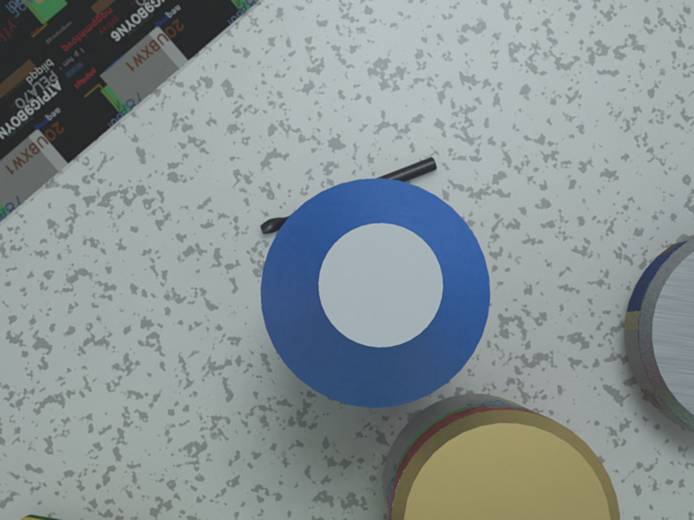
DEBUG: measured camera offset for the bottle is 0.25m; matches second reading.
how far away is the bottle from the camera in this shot 0.25m
